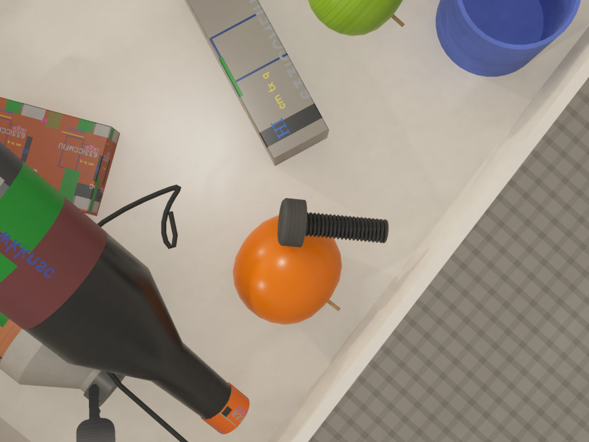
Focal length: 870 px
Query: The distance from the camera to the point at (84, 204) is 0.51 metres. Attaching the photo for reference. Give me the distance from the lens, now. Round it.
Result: 0.51 metres.
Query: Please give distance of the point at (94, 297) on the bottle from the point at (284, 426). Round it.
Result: 0.15 metres.
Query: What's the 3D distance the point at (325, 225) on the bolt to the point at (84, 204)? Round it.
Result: 0.15 metres.
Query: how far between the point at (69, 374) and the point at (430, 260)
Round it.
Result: 0.21 metres.
